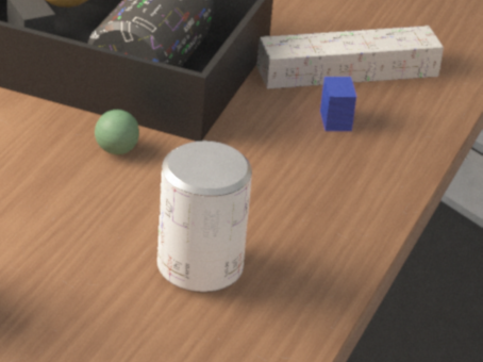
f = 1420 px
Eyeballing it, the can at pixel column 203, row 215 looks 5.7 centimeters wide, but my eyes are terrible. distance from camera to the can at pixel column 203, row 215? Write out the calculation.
Real size: about 7.2 cm
Edge pixels: (159, 214), (246, 219)
Apparent size = sqrt((246 - 159)^2 + (219 - 214)^2) = 87 px
Distance = focal length * real size / apparent size = 1420 * 7.2 / 87 = 117.5 cm
